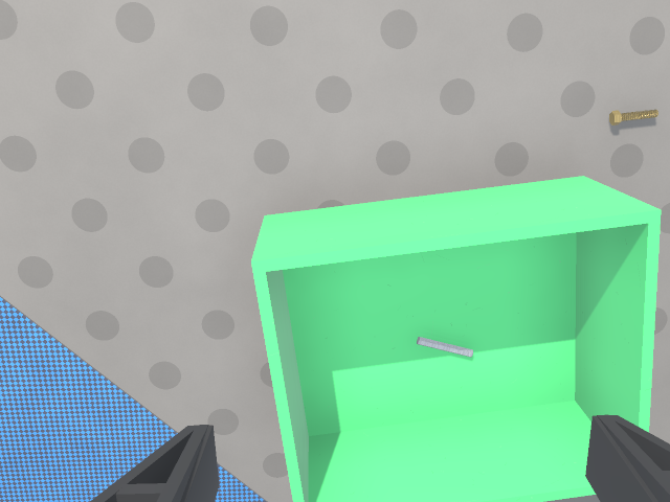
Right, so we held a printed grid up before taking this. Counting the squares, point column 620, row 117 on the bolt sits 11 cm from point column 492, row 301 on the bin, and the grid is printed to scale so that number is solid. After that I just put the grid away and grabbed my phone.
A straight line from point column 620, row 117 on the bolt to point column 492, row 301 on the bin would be 11 cm long.
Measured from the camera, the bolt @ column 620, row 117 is 28.4 cm away.
